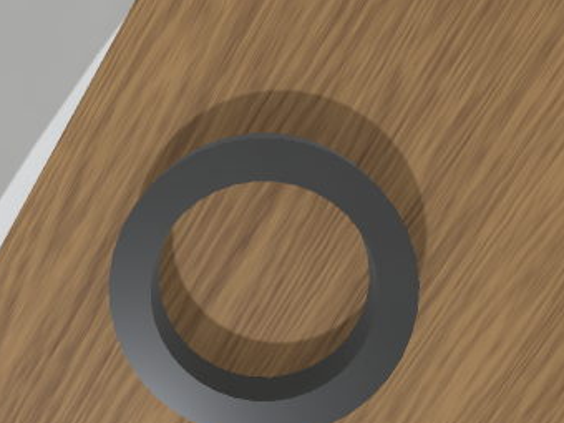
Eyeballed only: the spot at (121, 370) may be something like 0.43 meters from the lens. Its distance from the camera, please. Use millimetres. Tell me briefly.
Looks like 312 millimeters.

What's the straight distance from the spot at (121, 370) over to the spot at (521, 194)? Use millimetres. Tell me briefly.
About 158 millimeters apart.

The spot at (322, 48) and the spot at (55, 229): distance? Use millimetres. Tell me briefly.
approx 113 millimeters

